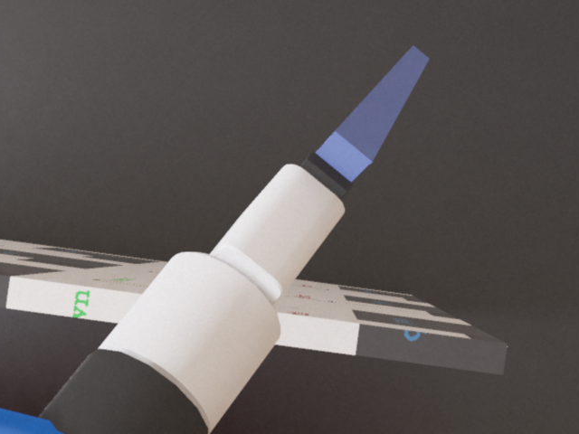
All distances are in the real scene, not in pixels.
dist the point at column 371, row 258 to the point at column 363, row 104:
123.2 cm
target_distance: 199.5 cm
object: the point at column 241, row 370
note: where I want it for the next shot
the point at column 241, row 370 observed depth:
65.8 cm
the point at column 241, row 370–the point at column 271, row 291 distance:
3.7 cm
